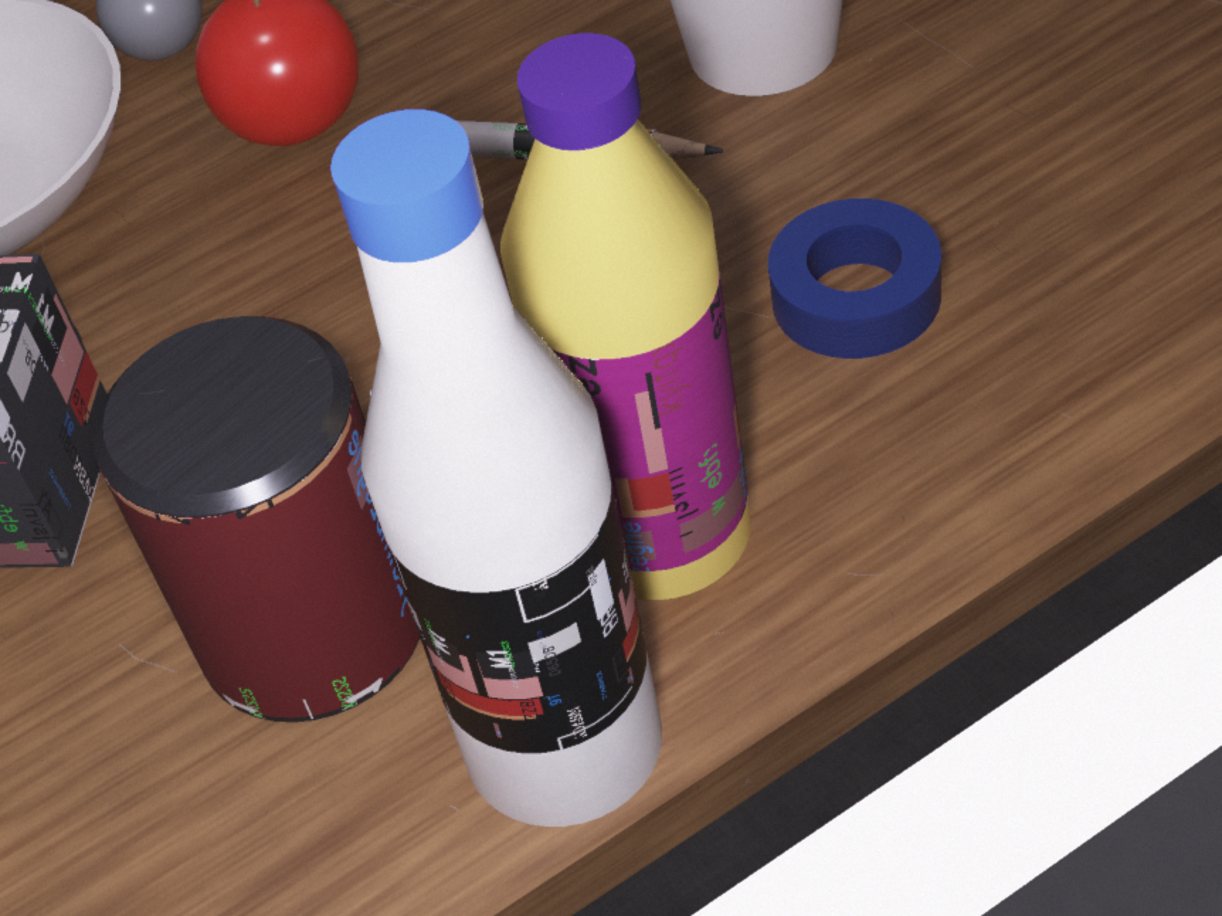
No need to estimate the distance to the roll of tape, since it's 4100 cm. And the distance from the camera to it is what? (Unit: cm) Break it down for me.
4100 cm can't be right, so I'll go by the picture.
Actual size ≈ 5.6 cm
Edges: (770, 278), (940, 278)
Size in pixels = 940 − 770 = 170 px
Focal length ≈ 2060 px
Distance = focal length × actual size ÷ size in pixels = 2060 × 5.6 ÷ 170 = 67.9 cm
